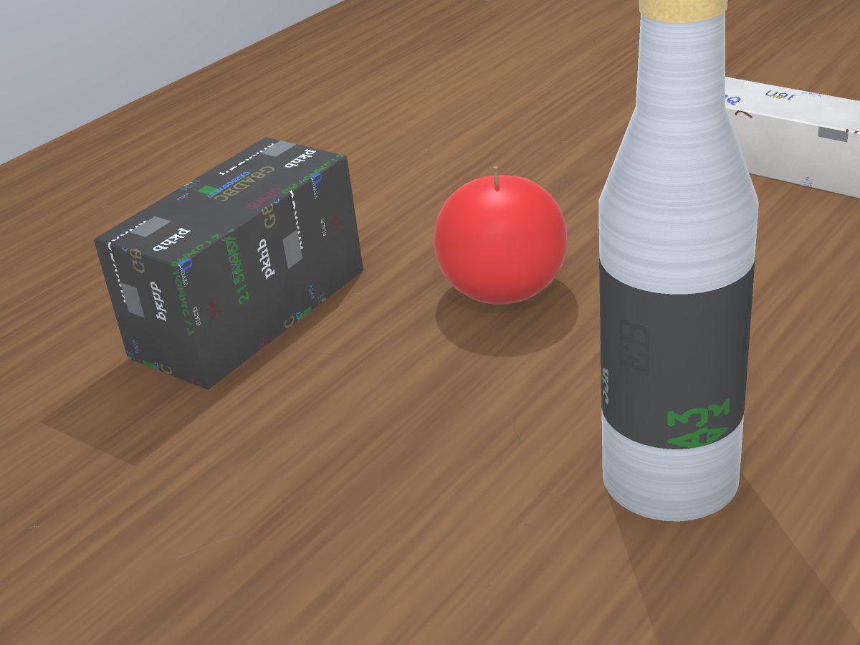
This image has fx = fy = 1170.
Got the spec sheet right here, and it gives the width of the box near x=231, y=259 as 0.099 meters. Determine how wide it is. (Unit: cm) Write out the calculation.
Physical span ≈ 9.9 cm (from the question)
So the width is 9.9 cm.
